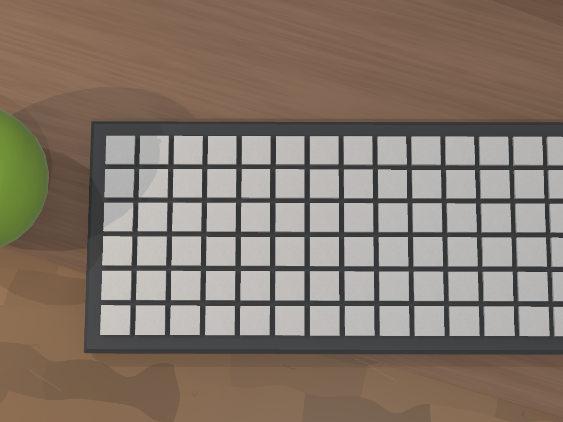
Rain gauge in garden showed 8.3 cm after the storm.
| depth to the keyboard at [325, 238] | 59.5 cm |
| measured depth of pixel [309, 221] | 59.9 cm |
